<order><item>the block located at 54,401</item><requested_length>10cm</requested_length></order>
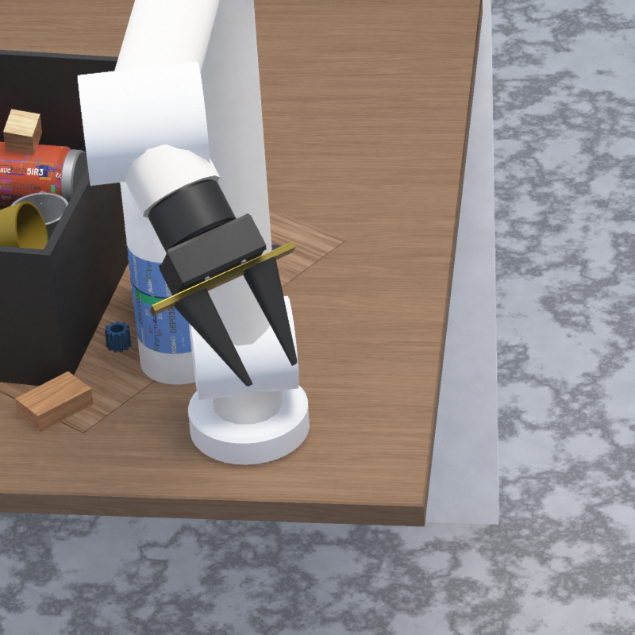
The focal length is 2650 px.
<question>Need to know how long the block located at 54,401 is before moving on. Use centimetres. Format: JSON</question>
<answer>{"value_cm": 8}</answer>
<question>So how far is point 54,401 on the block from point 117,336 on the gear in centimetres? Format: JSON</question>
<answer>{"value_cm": 13}</answer>
